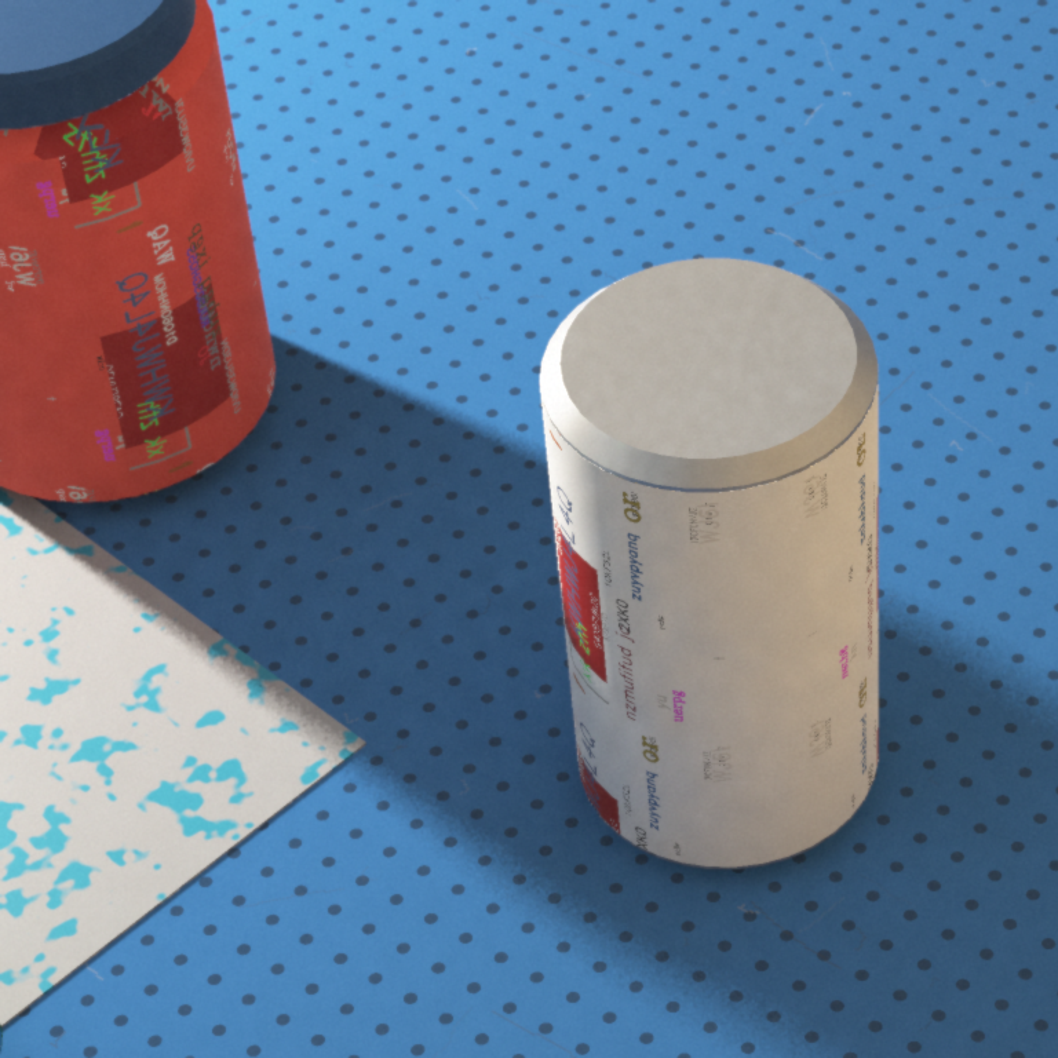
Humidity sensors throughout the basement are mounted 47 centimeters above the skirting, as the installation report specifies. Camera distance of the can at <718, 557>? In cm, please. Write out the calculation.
Physical size ≈ 6.4 cm
Edges: (558, 564), (878, 562)
Size in the image = sqrt((878 - 558)^2 + (564 - 562)^2) = 320 px
Focal length ≈ 3270 px
Distance = focal length * physical size / size in the image = 3270 * 6.4 / 320 = 65.4 cm
